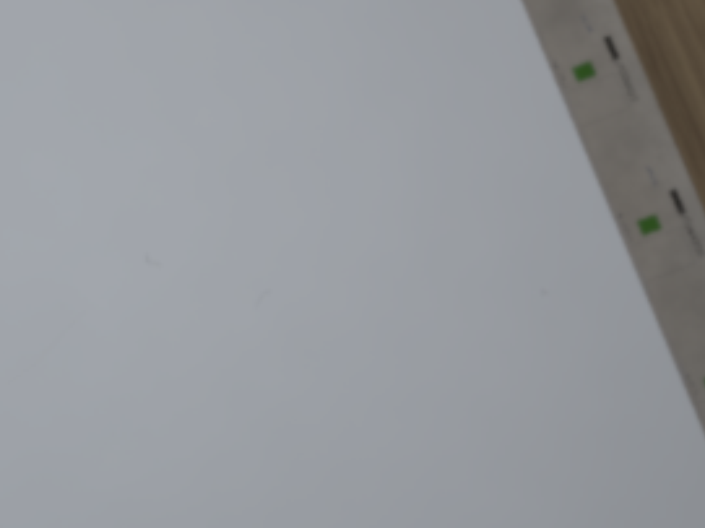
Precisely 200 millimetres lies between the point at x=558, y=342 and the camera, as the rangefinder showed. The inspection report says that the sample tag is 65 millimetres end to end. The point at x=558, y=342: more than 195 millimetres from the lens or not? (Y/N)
Y
